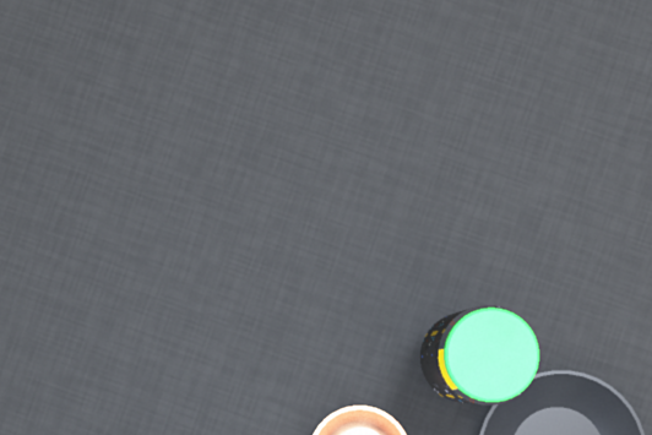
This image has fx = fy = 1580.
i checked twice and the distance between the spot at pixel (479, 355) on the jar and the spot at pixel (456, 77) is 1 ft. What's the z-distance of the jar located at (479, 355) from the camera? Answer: Approximately 4 ft
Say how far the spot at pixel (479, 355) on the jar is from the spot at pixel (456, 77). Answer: 1 ft
